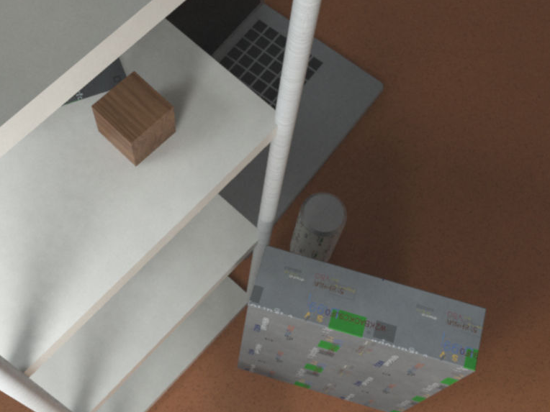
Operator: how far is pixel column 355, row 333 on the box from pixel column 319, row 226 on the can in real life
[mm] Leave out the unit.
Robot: 238
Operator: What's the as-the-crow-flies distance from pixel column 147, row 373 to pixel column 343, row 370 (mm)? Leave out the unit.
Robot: 254
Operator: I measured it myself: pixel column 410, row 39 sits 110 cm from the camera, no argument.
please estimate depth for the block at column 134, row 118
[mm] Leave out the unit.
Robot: 474
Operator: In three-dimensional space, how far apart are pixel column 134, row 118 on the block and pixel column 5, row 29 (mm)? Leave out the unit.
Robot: 205
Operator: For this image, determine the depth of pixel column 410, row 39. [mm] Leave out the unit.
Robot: 1100
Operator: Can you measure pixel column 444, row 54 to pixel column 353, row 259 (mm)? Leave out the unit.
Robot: 320
